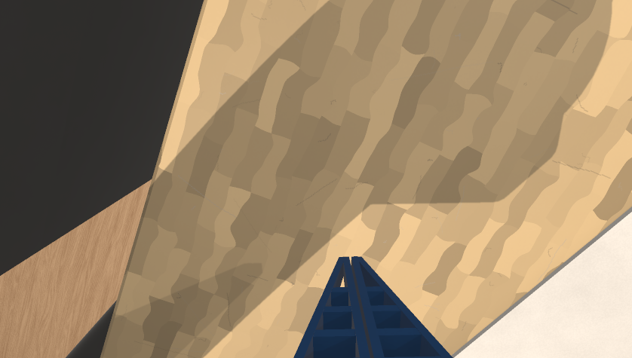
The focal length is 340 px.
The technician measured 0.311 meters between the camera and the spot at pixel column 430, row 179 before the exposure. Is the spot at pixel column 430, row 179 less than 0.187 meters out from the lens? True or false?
false

